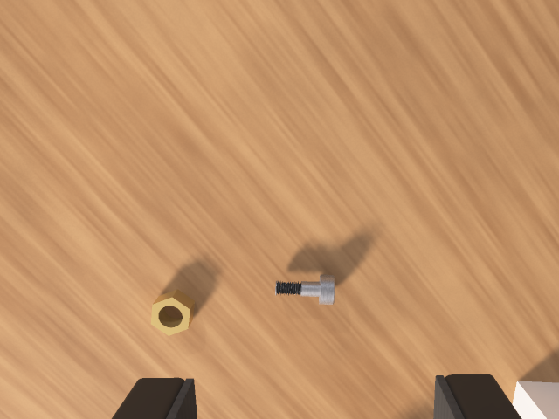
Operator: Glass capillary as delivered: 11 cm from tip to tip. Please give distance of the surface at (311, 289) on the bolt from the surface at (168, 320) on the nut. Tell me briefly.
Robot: Just about 8 cm.
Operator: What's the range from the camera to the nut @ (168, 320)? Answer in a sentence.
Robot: The depth is 23 cm.
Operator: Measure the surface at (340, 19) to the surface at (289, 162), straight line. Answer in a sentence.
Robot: It's about 7 cm.
